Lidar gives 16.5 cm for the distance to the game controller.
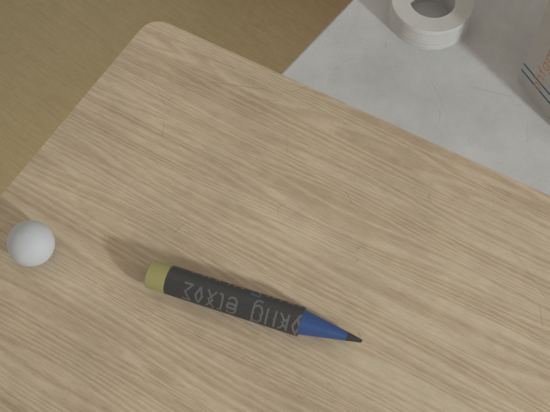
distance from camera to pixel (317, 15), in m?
1.735 m
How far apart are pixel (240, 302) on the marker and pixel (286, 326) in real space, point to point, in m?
0.03 m
